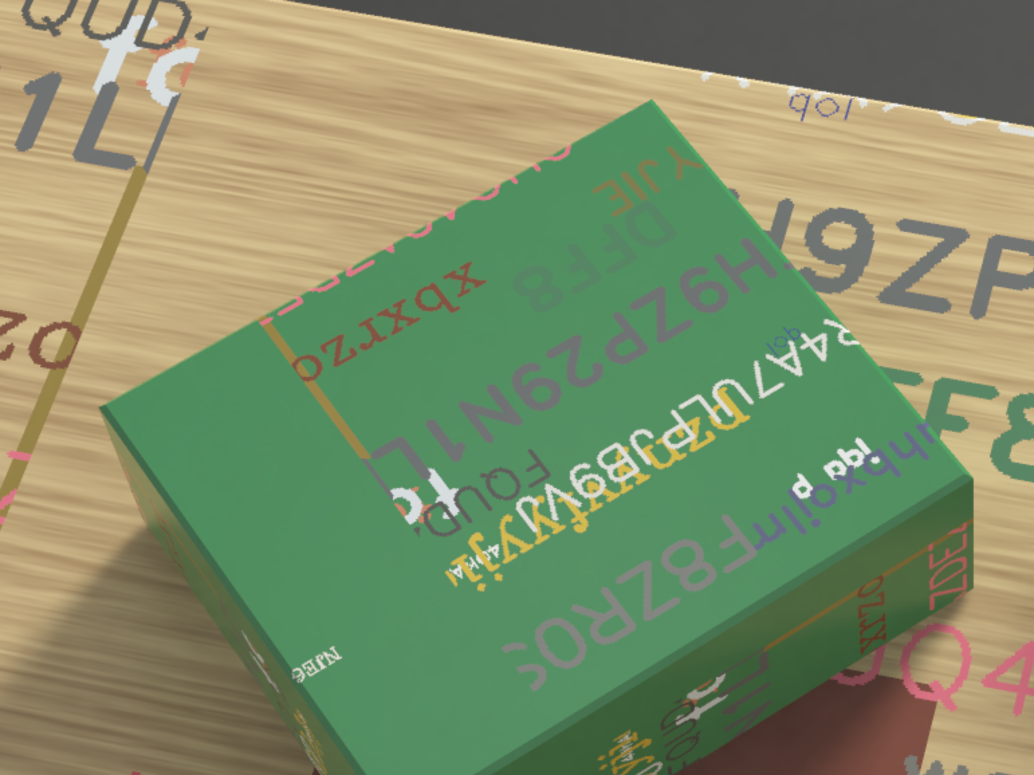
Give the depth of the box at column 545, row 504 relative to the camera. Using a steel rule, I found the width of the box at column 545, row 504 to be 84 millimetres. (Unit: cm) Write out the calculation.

Actual size ≈ 8.4 cm (your figure)
Opposite edges: (251, 675), (831, 312)
Size in pixels = sqrt((831 - 251)^2 + (675 - 312)^2) = 684 px
Focal length ≈ 3490 px
Depth = focal length * actual size / size in pixels = 3490 * 8.4 / 684 = 42.9 cm
